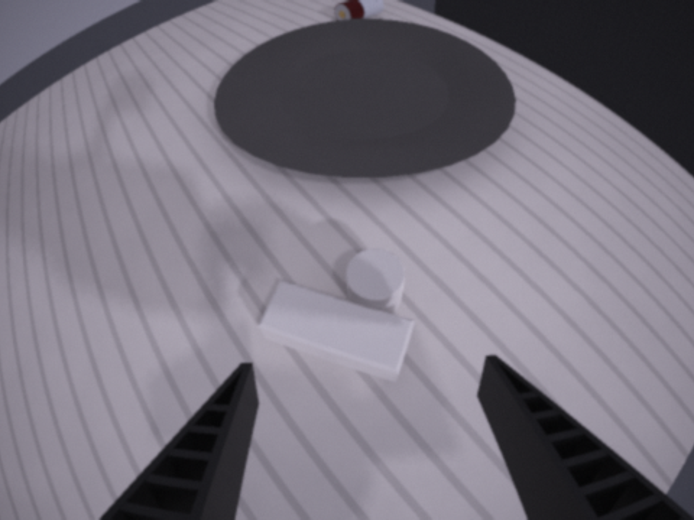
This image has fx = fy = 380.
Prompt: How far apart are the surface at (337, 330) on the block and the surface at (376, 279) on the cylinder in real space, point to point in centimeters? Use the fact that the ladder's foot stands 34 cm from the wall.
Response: Roughly 2.7 cm in a straight line.

